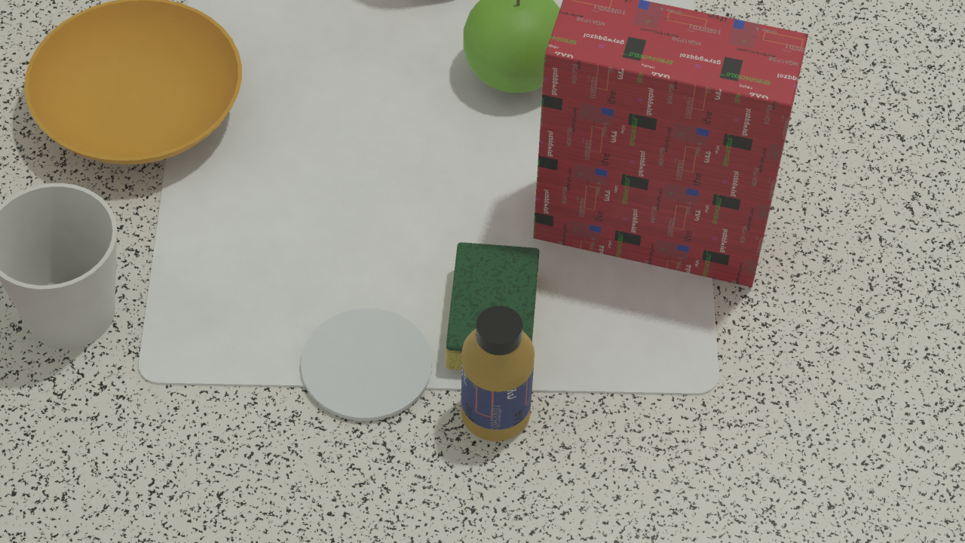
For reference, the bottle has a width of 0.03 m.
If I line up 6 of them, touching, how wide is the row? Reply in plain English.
Going by the figure you gave, it's 0.18 m.
